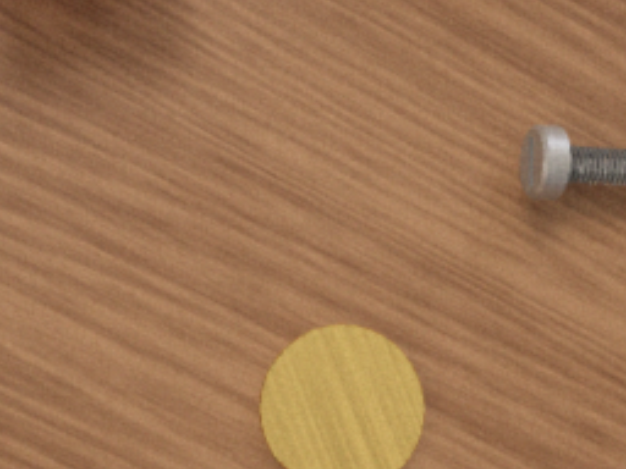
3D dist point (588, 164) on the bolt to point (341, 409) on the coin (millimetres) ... 53
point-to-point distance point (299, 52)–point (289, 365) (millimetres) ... 48
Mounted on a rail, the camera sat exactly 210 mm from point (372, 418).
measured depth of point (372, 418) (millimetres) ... 210
